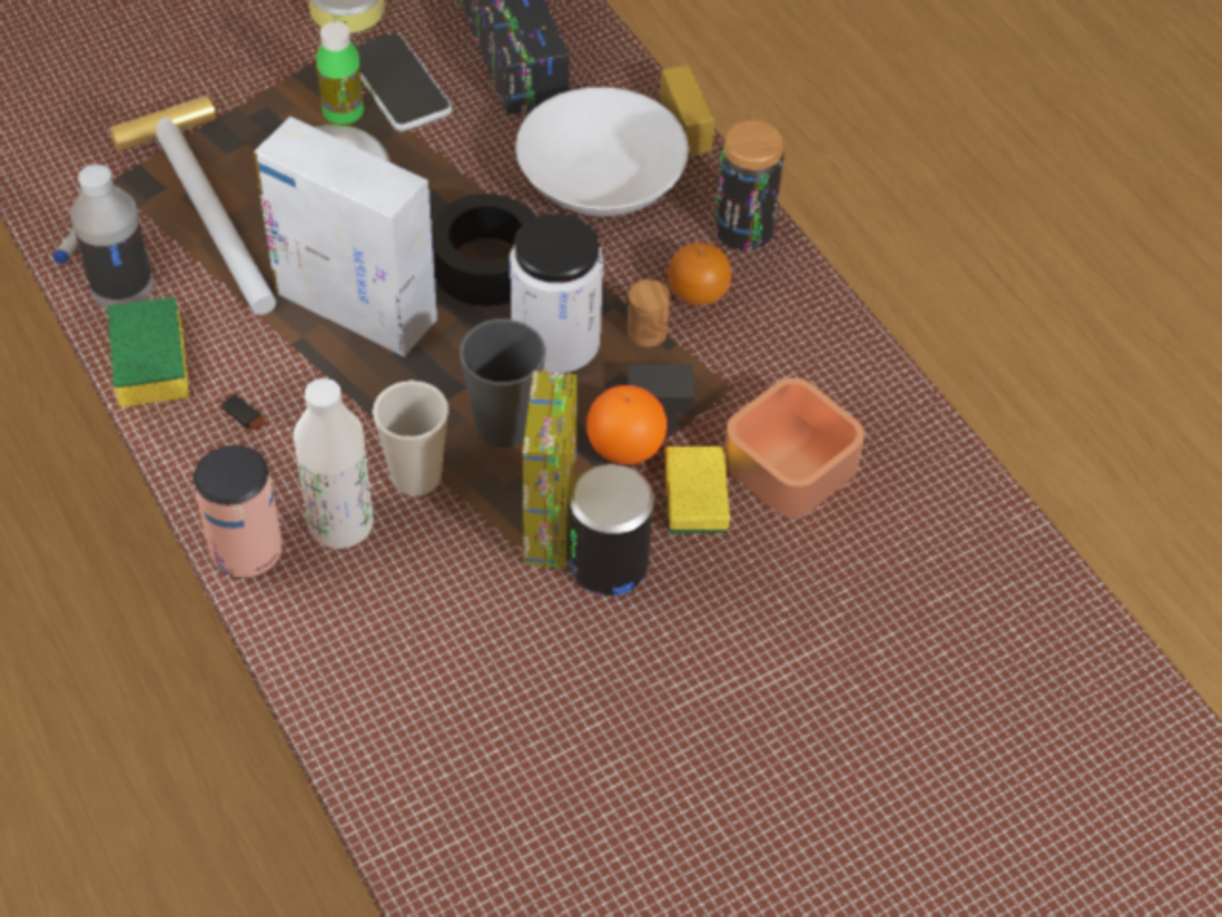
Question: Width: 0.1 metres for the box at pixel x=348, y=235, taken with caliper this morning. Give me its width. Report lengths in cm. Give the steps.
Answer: Actual size ≈ 10.0 cm (from the question)
No estimate is needed, so the answer is 10.0 cm.
